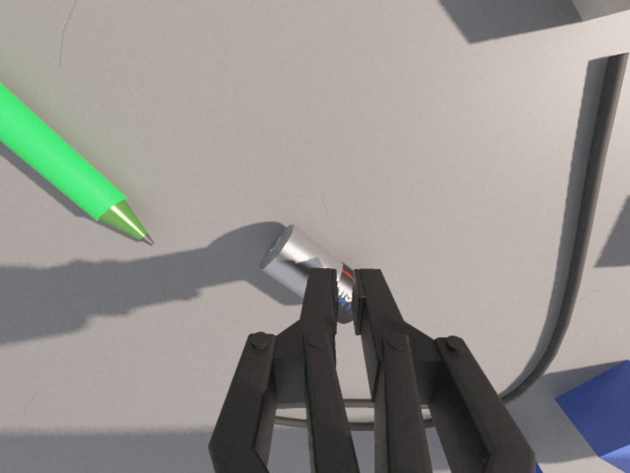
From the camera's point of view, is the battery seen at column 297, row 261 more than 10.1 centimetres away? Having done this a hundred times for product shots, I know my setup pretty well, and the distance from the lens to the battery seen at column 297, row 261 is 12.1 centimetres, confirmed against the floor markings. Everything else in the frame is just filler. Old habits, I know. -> yes
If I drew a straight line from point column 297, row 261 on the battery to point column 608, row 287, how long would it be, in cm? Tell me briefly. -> From point column 297, row 261 on the battery to point column 608, row 287 it is 17.8 centimetres.
